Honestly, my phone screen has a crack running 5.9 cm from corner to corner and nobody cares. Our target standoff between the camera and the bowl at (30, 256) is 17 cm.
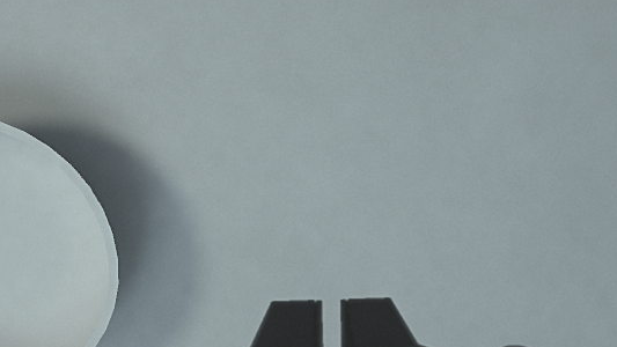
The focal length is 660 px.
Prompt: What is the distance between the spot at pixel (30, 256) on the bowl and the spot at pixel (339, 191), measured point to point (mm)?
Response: 109 millimeters

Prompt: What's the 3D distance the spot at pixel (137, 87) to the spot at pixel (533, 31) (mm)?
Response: 130 millimeters

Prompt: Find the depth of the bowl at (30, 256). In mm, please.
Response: 233 millimeters

